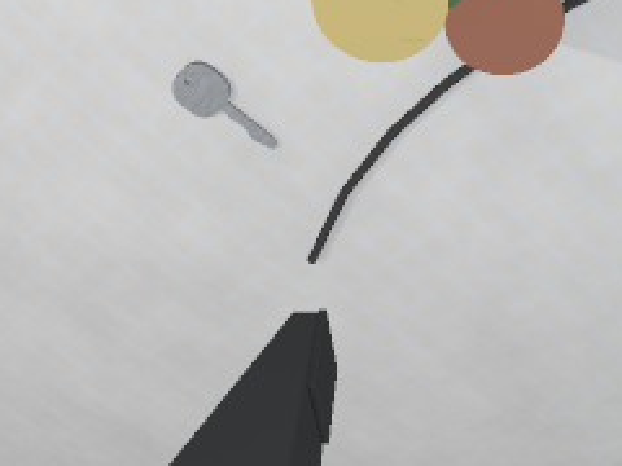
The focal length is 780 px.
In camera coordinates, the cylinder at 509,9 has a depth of 25.9cm.
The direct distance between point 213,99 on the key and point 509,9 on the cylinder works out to 15cm.
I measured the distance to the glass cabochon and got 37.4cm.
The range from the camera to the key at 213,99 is 35.5cm.
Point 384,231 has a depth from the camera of 39.5cm.
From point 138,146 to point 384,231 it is 13.1cm.
